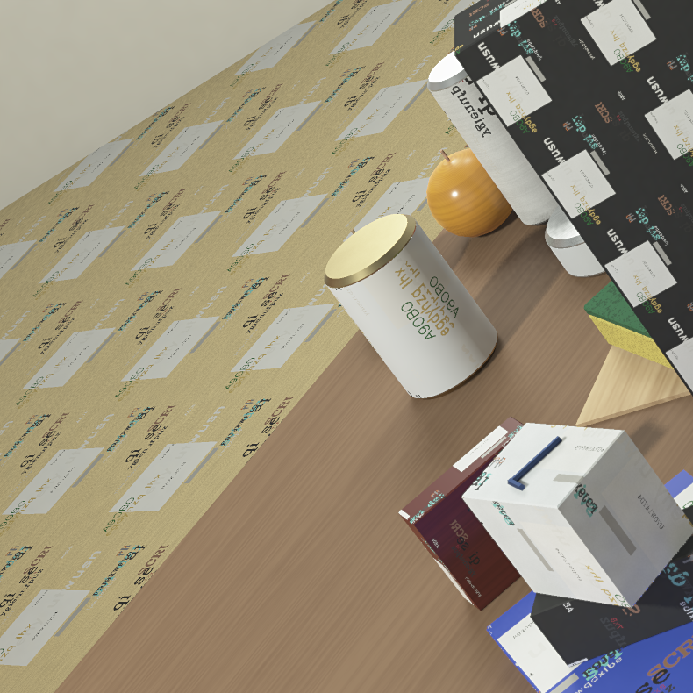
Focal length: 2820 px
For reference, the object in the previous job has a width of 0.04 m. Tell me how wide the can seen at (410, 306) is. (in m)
0.07
